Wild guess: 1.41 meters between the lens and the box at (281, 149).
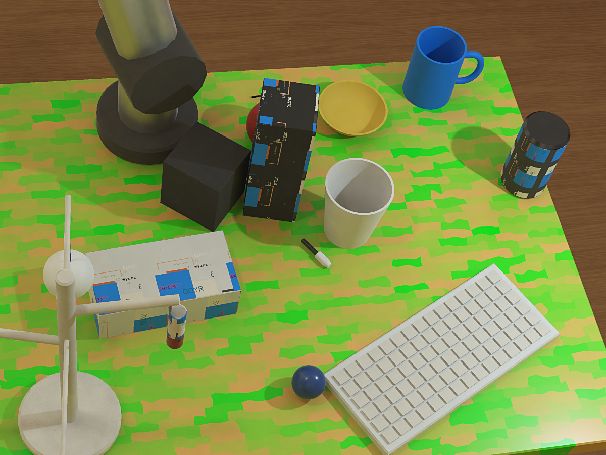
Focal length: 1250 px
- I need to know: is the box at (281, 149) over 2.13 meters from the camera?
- no
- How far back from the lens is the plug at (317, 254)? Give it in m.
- 1.65 meters
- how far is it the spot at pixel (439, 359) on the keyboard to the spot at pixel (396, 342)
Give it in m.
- 0.06 meters
